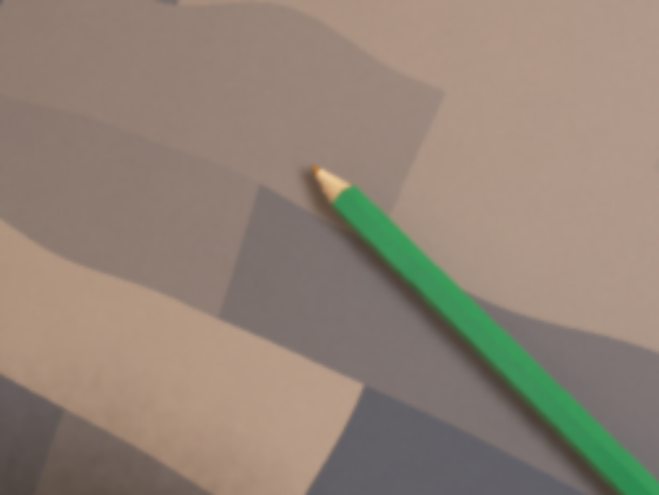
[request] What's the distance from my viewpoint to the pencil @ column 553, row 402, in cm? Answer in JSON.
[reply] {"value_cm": 23}
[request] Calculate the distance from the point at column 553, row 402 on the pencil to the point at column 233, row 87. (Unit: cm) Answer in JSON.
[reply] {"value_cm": 12.3}
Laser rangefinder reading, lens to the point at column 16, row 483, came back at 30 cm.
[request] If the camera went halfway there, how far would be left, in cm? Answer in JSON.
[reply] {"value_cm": 15}
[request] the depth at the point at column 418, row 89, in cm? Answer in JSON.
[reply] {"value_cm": 25.7}
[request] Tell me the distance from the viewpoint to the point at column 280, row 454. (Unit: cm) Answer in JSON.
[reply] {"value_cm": 26.7}
